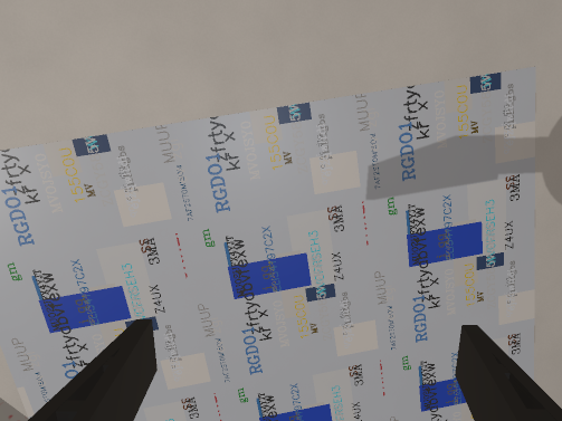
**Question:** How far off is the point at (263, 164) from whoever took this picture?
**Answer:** The camera is 24.8 cm from the point at (263, 164).

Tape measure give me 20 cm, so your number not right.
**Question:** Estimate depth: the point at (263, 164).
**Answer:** That's 20 cm.

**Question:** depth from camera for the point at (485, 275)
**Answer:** The camera is 22.1 cm from the point at (485, 275).

